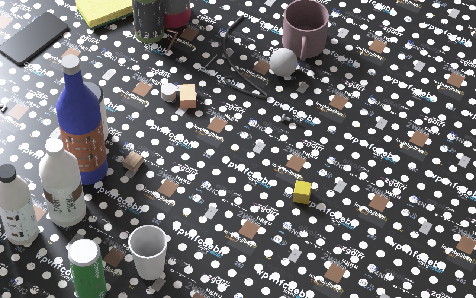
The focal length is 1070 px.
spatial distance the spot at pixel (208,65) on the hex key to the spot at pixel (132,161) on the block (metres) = 0.29
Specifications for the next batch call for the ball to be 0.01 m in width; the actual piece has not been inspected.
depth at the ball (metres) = 2.11
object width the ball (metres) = 0.06
